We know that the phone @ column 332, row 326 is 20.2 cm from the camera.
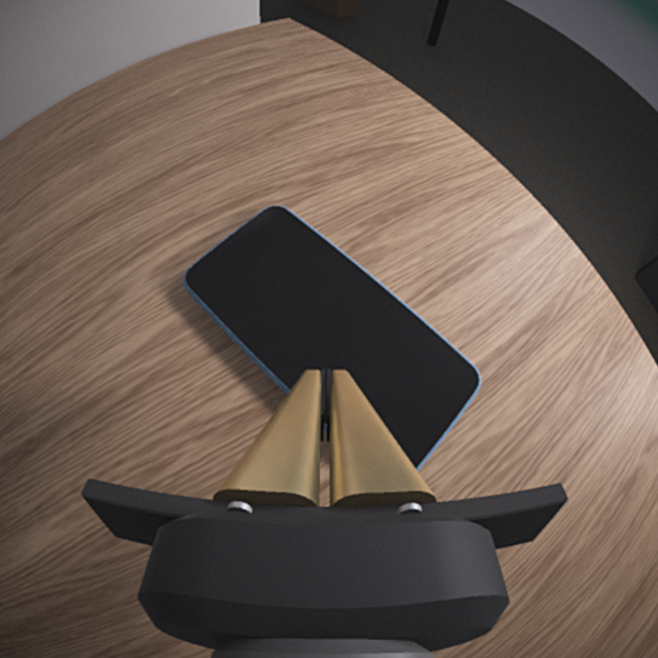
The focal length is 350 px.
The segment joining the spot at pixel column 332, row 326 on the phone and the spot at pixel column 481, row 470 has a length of 12.6 cm.
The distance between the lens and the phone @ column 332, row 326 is 20.2 cm.
